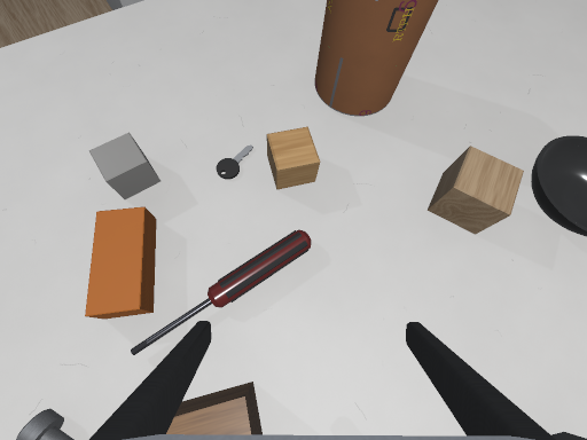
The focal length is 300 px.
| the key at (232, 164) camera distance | 24.2 cm |
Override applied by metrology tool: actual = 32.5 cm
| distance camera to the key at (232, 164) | 32.5 cm |
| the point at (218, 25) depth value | 41.1 cm |
